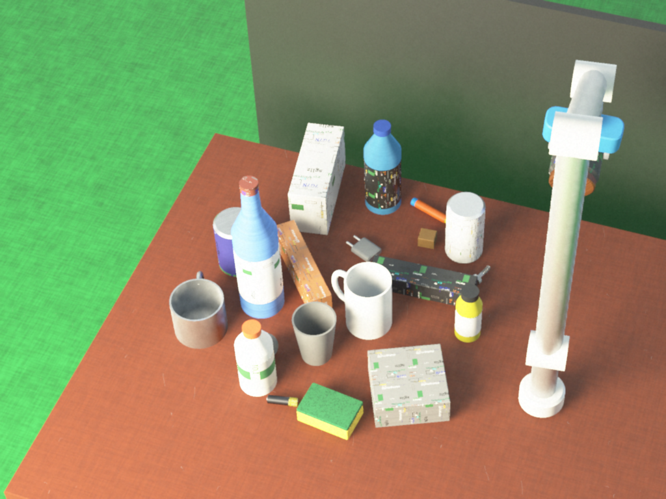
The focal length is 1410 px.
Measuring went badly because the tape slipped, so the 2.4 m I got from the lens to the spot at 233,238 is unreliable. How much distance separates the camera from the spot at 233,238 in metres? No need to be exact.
2.3
